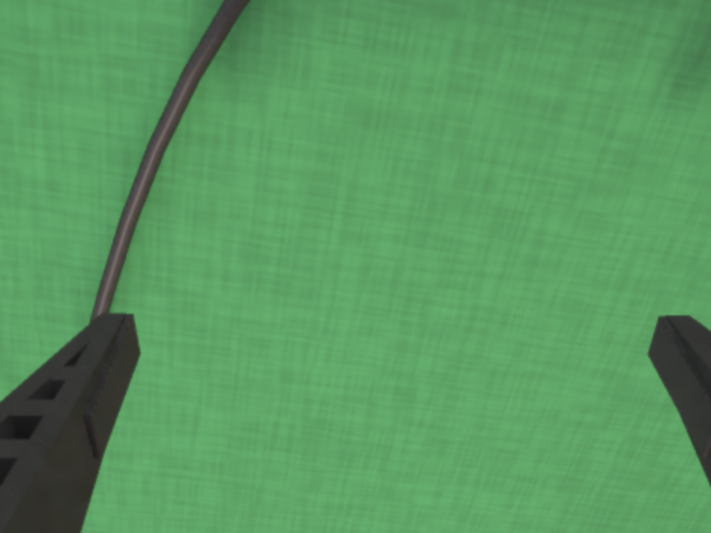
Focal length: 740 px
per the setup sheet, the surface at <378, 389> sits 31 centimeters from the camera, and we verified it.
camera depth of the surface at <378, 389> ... 31 centimeters
